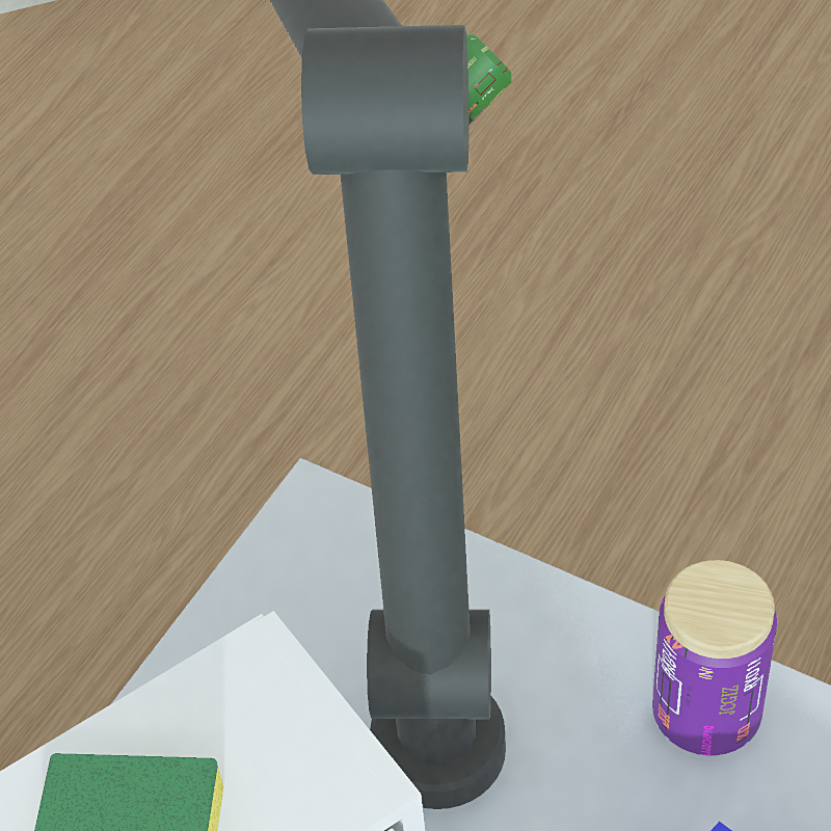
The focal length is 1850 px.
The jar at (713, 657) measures 0.08 m across.
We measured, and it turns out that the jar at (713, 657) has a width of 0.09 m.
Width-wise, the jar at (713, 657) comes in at 0.09 m.
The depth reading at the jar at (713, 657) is 1.46 m.
